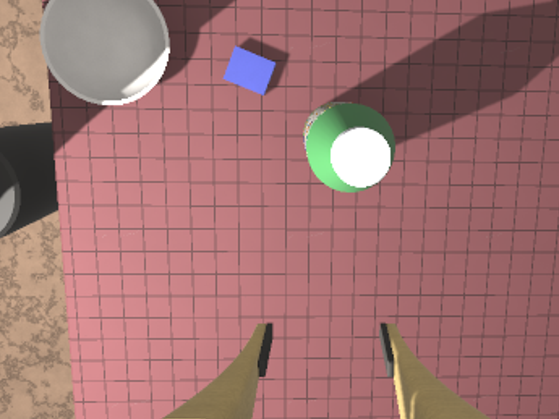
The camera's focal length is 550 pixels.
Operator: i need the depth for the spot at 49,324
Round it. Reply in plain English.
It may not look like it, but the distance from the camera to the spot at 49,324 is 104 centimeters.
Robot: You said it's 104 centimeters.
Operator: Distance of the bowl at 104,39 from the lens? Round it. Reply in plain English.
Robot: 32 centimeters.
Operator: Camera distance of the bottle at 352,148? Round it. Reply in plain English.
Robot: Depth: 20 centimeters.
